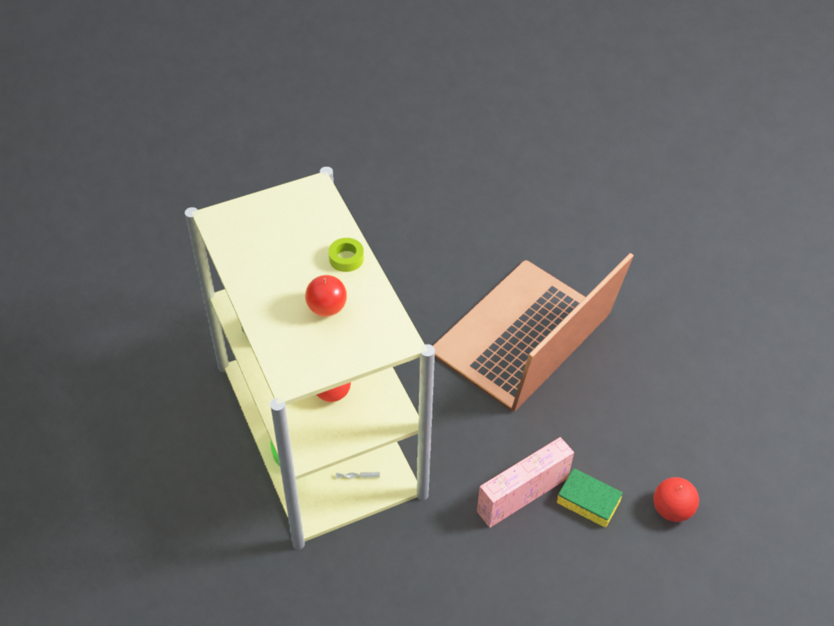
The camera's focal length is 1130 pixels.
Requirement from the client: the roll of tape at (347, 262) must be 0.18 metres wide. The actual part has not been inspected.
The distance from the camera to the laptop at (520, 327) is 2.2 metres.
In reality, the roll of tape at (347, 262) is 0.05 metres wide.
